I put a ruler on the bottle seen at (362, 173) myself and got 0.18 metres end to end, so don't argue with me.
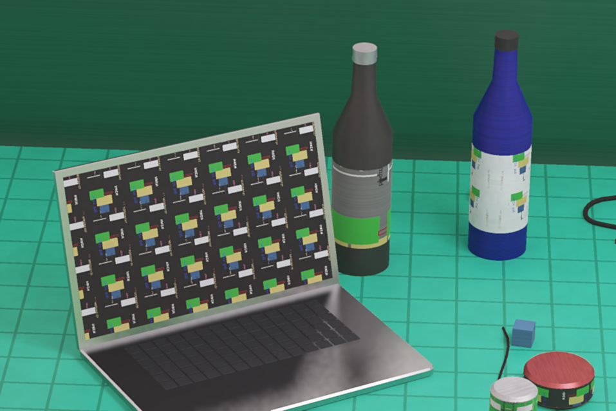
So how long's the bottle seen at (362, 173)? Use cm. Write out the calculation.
True size = 18.0 cm (given)
So the length is 18.0 cm.
